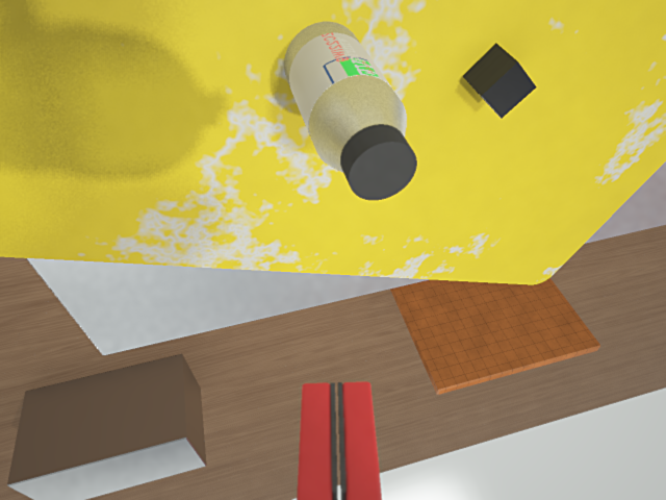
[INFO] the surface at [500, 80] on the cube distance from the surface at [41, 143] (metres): 0.258
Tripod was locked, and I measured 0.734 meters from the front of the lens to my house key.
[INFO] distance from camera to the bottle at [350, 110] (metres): 0.191
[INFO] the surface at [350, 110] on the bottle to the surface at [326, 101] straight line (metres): 0.013
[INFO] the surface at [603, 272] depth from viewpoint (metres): 2.565
